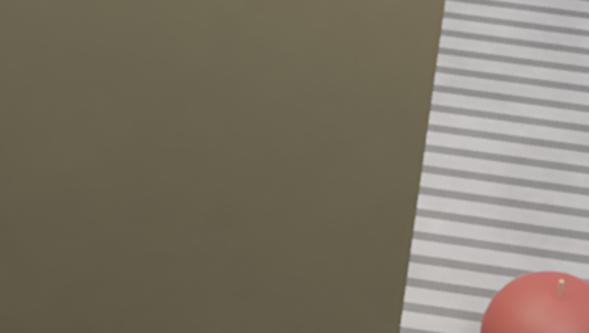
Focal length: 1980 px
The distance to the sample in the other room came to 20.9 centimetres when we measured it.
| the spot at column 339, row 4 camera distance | 73.9 centimetres |
